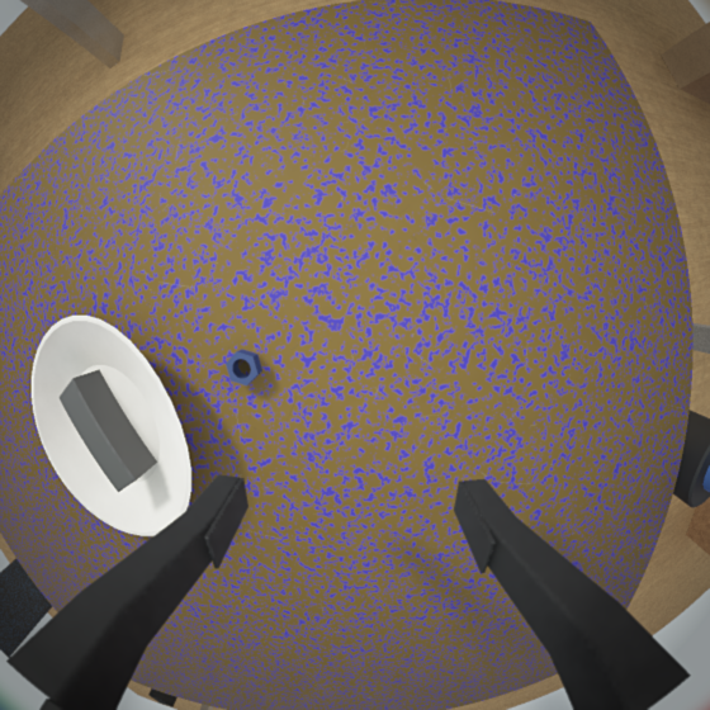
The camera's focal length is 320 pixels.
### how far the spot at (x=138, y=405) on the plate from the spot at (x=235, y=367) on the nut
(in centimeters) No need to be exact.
8

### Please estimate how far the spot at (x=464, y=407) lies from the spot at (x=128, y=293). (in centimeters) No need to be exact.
21

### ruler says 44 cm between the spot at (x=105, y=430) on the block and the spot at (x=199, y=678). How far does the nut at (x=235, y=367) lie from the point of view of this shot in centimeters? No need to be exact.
16

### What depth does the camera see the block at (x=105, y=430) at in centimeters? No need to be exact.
15

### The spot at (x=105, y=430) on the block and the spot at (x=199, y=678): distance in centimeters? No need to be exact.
44

